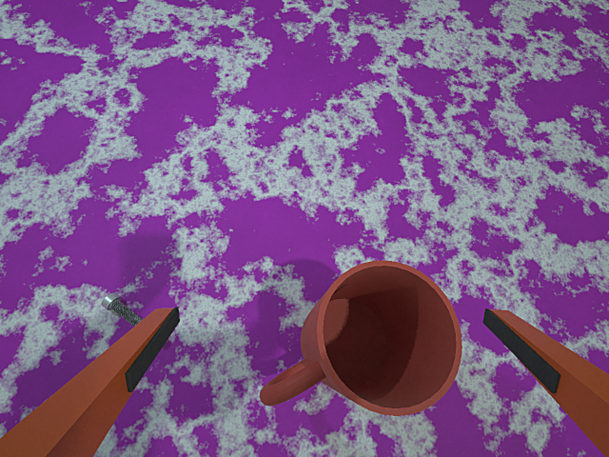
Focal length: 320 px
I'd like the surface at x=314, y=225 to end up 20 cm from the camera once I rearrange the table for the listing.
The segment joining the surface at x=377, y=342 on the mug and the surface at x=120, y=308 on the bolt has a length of 20.4 cm.
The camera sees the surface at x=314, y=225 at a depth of 29.9 cm.
